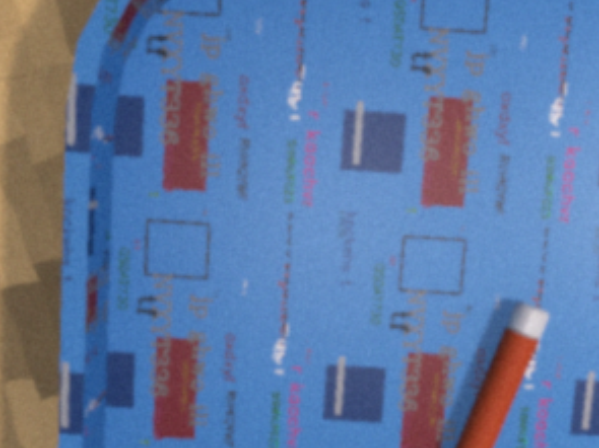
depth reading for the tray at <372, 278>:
226 millimeters
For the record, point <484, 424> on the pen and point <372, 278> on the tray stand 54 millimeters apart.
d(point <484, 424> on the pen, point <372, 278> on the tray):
54 millimeters
